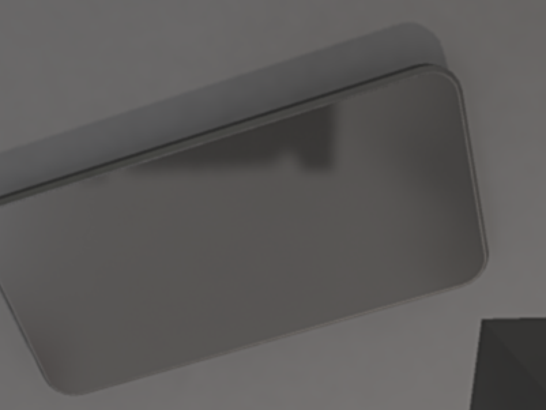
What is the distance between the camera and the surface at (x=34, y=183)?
17 centimeters
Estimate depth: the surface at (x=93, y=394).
20 centimeters
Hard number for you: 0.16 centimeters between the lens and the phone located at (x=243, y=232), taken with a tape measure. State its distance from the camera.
0.16 centimeters can't be right. It looks like about 18 centimeters.
